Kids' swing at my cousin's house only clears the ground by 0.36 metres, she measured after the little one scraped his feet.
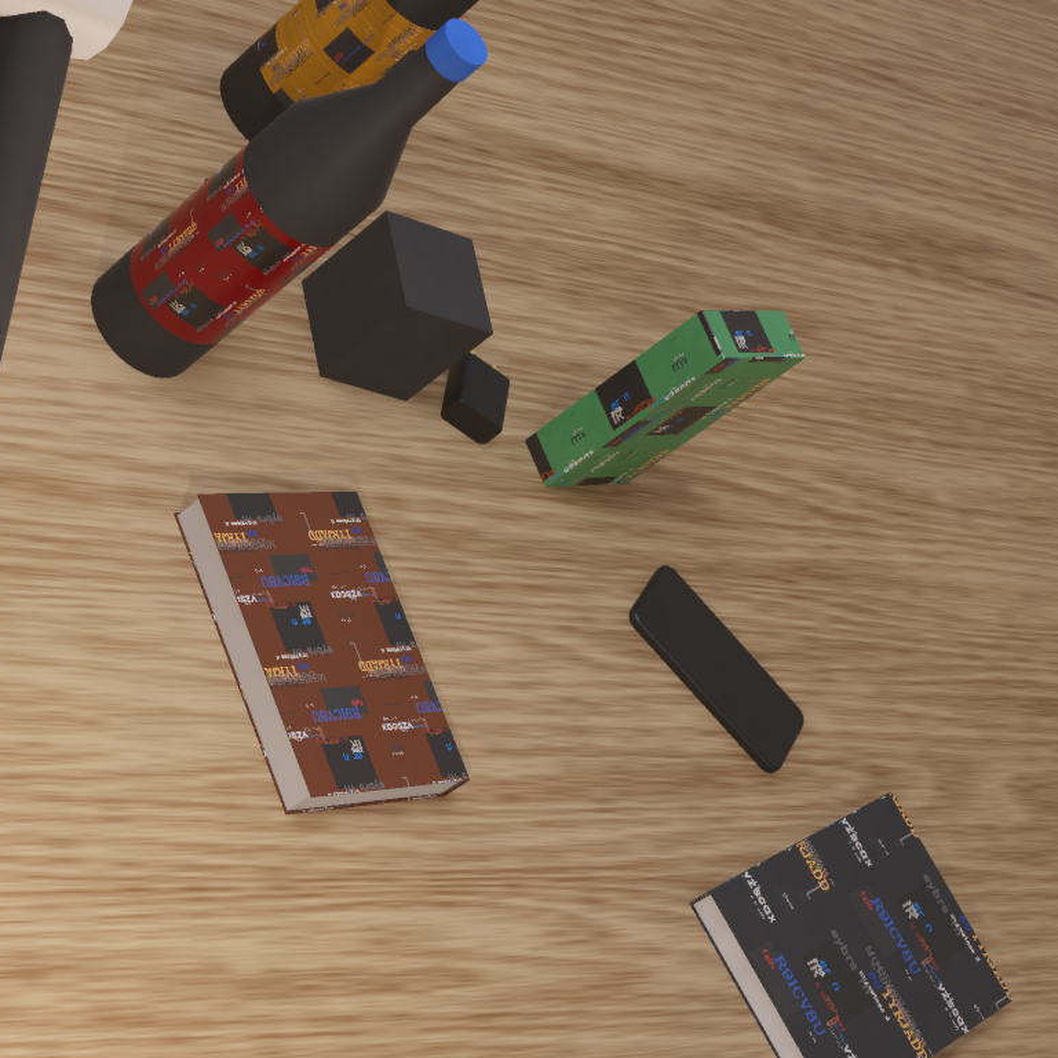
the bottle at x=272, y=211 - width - 0.07 metres
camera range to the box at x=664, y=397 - 2.03 metres
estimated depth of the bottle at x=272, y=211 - 1.79 metres
